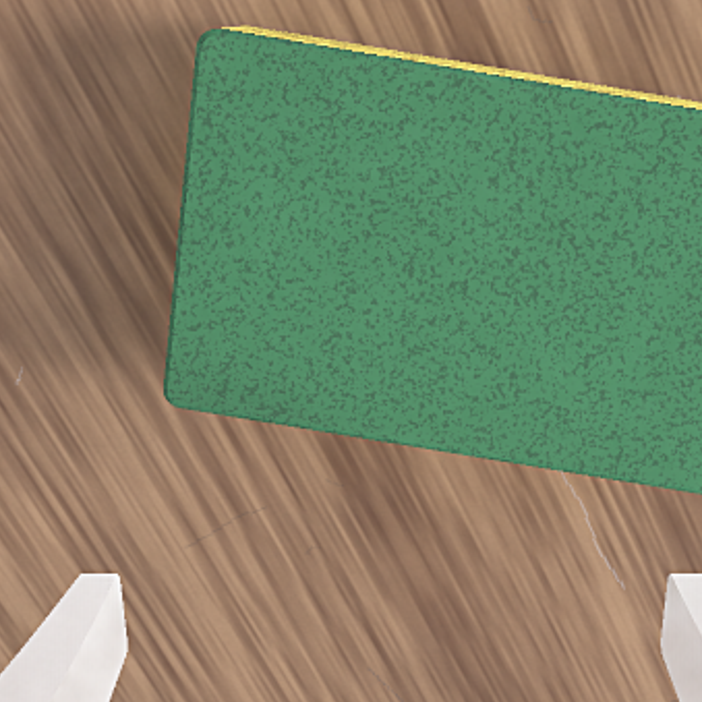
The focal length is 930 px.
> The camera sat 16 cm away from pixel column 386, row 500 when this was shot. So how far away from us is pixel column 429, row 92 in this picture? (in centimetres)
11 cm
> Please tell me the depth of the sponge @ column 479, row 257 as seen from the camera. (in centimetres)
12 cm
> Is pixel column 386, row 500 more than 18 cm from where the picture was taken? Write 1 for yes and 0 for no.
0
